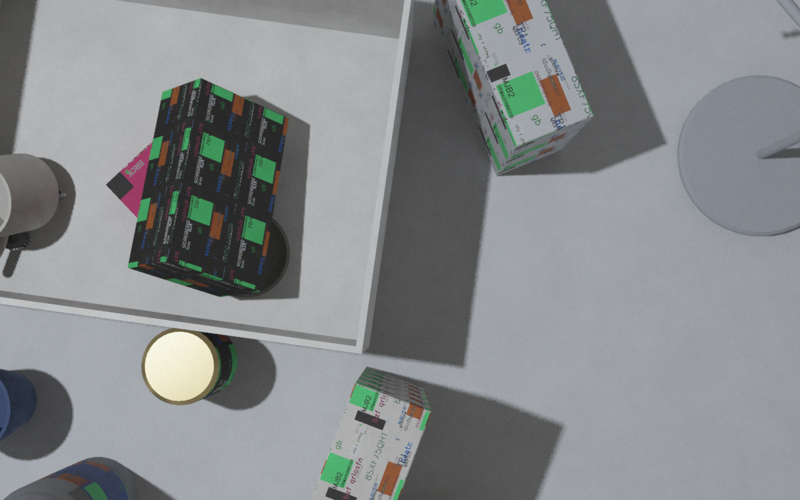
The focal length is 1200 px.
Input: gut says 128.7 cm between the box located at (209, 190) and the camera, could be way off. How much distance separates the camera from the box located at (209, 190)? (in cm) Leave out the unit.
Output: 102.1
